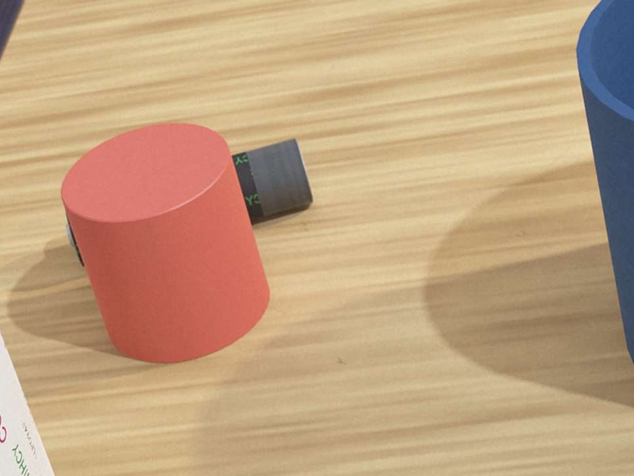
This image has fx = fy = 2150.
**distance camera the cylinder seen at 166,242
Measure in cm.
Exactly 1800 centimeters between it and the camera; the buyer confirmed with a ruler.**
1800 centimeters can't be right. It looks like about 51.8 centimeters.

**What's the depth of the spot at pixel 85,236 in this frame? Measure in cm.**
~52.4 centimeters

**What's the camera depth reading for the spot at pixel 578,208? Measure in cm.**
~55.4 centimeters

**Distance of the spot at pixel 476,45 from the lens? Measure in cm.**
~63.5 centimeters

